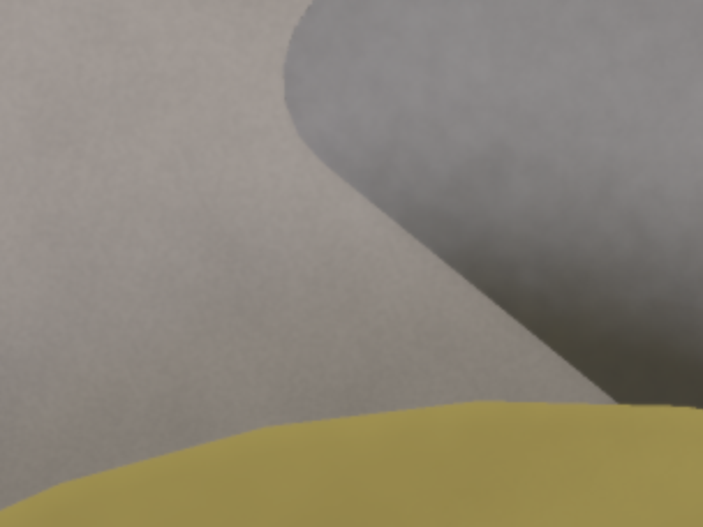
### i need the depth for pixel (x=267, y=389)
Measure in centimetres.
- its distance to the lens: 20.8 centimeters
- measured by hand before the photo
20.8 centimeters.

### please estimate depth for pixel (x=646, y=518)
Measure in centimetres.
It's 20.2 centimeters away.

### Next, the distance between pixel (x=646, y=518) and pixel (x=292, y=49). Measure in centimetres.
8.9 centimeters

